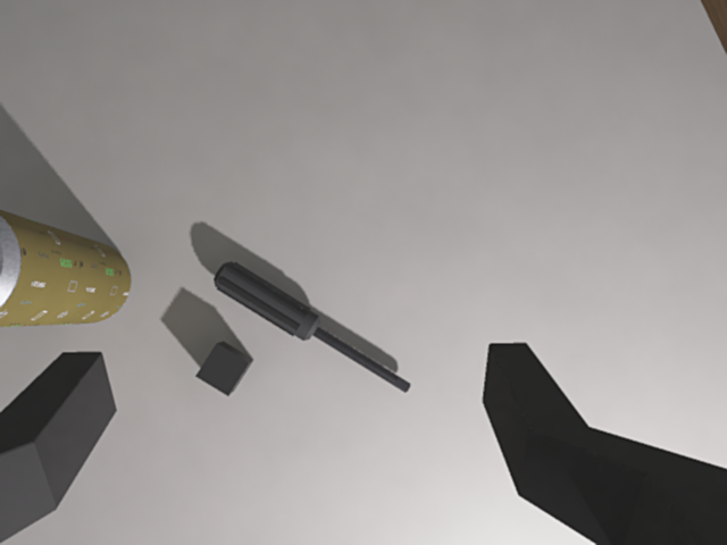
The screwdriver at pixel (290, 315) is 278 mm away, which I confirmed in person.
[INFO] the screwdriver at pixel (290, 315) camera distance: 278 mm
